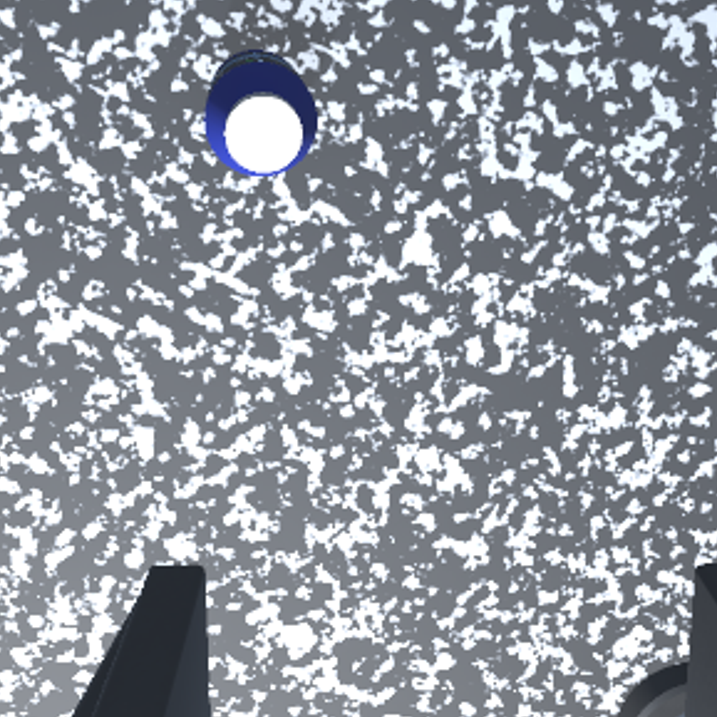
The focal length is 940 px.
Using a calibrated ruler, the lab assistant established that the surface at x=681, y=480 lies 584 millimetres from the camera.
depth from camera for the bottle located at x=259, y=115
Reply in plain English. Depth: 352 millimetres.
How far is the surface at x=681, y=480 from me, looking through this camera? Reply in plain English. It's 584 millimetres away.
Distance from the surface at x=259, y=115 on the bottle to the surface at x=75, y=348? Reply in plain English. I get 208 millimetres.
